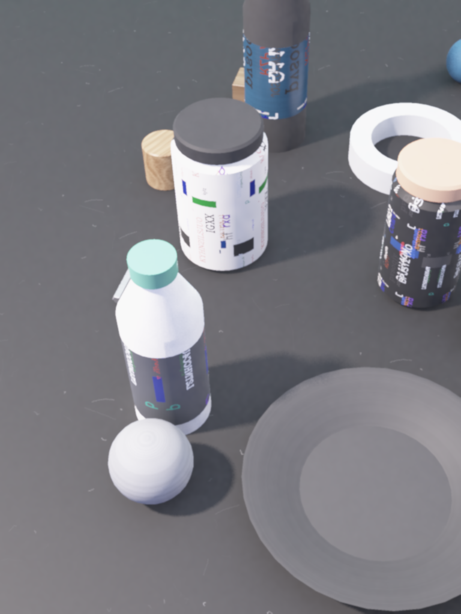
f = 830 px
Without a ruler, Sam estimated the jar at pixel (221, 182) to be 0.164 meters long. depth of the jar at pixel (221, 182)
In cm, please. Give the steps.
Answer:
True size: about 14.2 cm
Edge pixels: (219, 98), (219, 270)
Size in pixels = 270 - 98 = 172 px
Distance from the camera = focal length * true size / size in pixels = 830 * 14.2 / 172 = 68.5 cm
